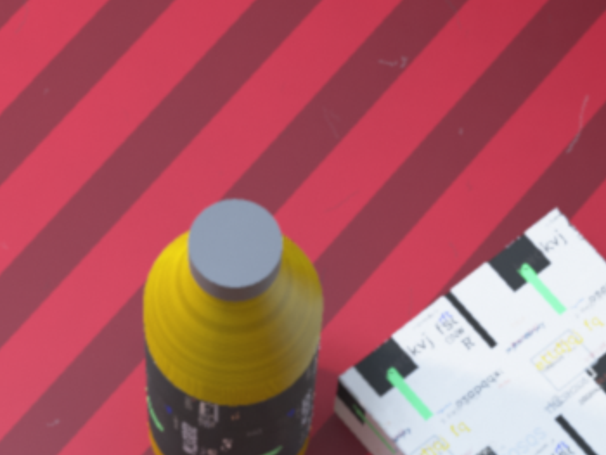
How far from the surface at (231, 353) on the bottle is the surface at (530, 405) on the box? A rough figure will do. 15 centimetres.
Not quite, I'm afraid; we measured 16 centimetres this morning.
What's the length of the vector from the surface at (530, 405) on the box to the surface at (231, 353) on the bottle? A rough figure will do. 16 centimetres.
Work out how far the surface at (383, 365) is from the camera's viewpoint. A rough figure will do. 128 centimetres.
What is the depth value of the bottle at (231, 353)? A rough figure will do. 116 centimetres.
